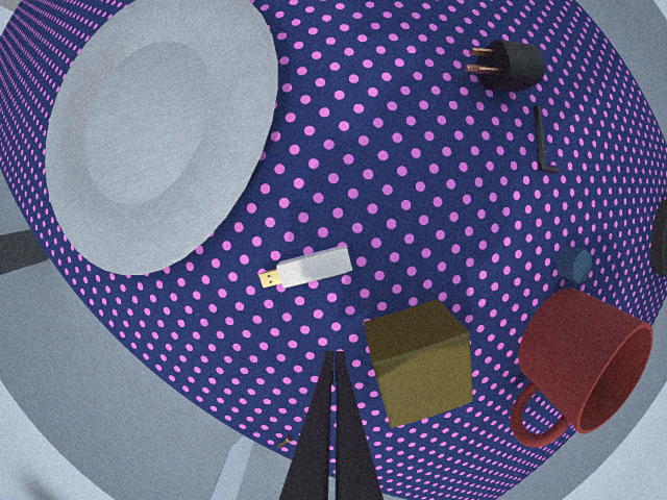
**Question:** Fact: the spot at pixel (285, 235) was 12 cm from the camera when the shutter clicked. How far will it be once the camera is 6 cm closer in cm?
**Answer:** 6

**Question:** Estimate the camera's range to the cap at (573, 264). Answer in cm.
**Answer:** 10.6

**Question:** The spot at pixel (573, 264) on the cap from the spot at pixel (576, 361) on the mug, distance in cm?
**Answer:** 5.2

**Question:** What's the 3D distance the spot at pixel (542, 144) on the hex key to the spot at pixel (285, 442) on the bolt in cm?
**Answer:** 22.5

